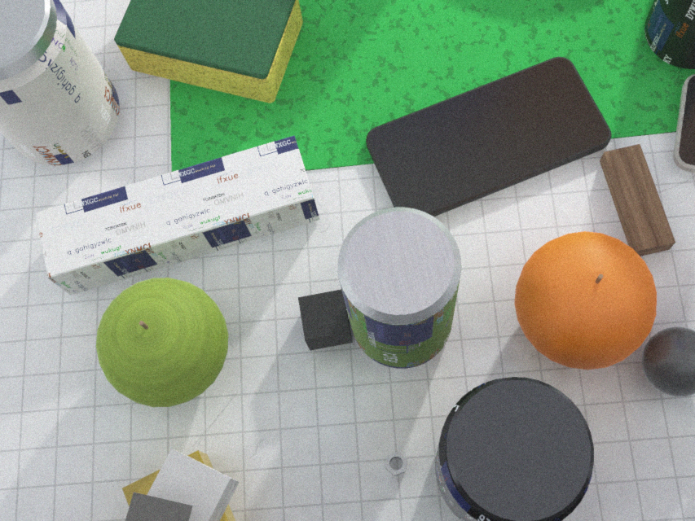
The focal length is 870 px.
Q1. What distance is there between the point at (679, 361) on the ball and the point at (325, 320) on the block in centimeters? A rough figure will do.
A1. 21 centimeters.

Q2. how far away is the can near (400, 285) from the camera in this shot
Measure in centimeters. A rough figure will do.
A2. 46 centimeters.

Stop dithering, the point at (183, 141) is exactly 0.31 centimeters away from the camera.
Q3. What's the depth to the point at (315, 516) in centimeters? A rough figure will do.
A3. 54 centimeters.

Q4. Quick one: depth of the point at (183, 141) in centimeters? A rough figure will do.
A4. Roughly 63 centimeters. The 0.31 centimeters figure must have the wrong number or unit.

